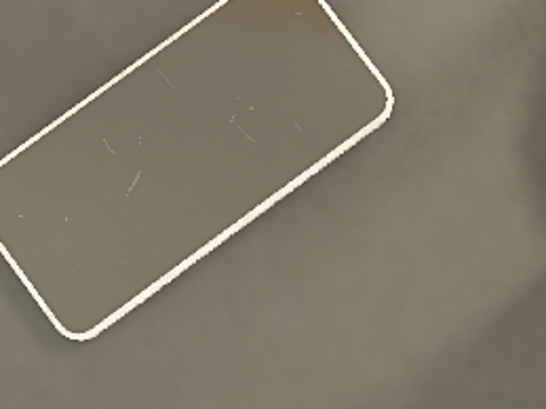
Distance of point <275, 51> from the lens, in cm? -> approx. 66.8 centimeters
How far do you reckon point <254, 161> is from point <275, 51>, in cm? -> approx. 4.2 centimeters
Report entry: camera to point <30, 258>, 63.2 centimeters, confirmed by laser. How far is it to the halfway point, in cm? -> 31.6 centimeters
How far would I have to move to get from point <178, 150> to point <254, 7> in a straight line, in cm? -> approx. 5.7 centimeters
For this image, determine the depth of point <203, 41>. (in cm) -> approx. 63.7 centimeters
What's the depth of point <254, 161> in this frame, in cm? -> approx. 63.1 centimeters
